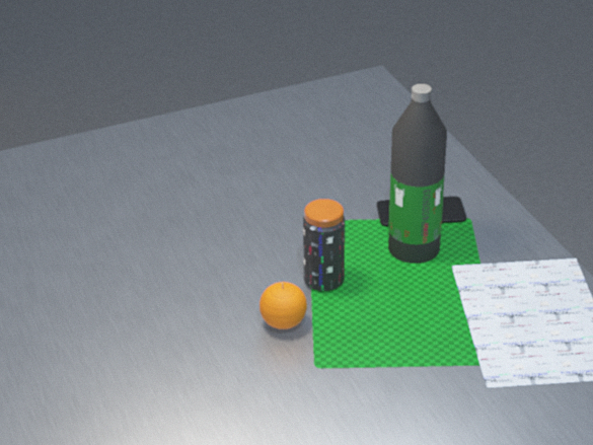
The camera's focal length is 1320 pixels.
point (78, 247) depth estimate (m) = 2.3
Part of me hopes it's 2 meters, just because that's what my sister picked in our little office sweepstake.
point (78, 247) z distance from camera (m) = 2.3
